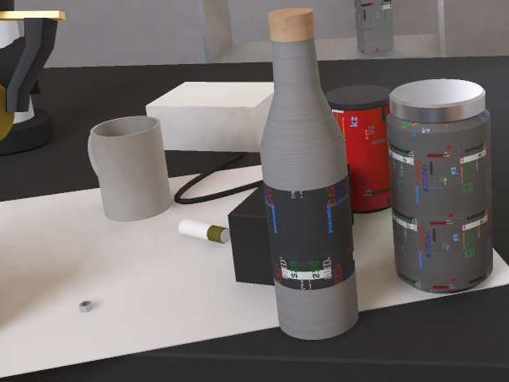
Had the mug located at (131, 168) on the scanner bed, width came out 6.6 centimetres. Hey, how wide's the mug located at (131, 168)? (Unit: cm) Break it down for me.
True span ≈ 6.6 cm, as given
There's nothing to calculate: the width is 6.6 cm.
